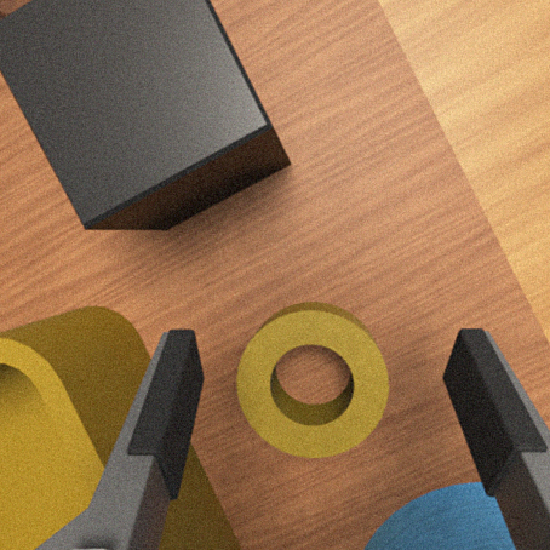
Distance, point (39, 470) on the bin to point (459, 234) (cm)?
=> Approx. 21.1 centimeters
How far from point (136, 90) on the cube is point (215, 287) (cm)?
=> Approx. 8.5 centimeters
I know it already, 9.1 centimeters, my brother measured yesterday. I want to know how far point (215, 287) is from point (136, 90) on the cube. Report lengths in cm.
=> 9.1 centimeters
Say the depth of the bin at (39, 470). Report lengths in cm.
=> Approx. 20 centimeters
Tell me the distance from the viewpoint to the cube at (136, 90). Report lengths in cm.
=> Approx. 11.3 centimeters
